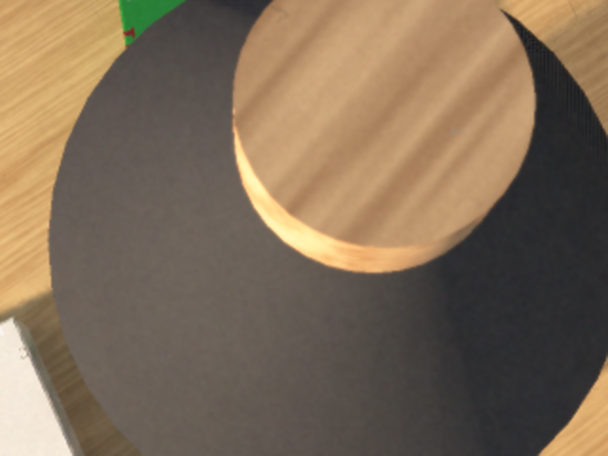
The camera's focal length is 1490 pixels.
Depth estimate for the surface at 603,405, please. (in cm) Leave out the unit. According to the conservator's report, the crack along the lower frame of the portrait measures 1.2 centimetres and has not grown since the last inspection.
45.6
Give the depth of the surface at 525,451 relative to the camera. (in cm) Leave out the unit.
21.7
